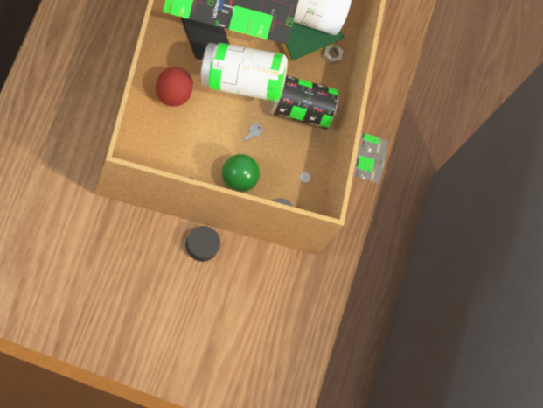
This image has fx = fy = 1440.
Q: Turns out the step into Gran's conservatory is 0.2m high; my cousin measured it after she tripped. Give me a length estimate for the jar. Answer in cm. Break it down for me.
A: Depth ≈ 245.5 cm
Edges: (202, 63), (284, 78)
Span in pixels = √((284 - 202)² + (78 - 63)²) = 83 px
Actual span = depth · span in pixels / focal length = 245.5 · 83 / 1440 = 14.2 cm
